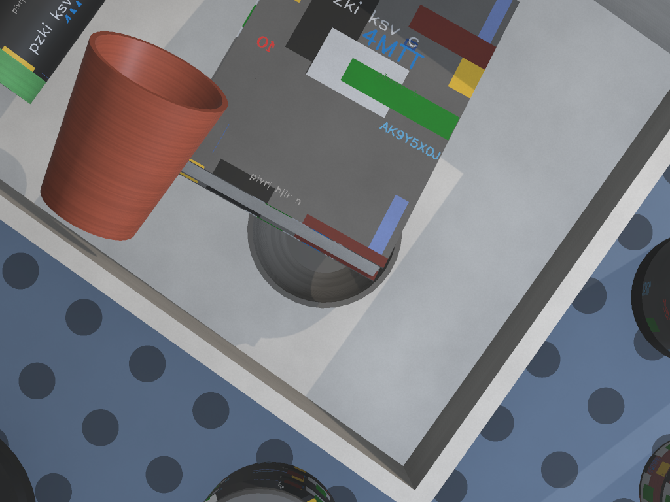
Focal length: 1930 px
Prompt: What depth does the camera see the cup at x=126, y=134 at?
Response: About 93.9 cm

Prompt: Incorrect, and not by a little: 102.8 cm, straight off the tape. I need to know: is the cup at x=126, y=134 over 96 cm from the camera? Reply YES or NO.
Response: YES

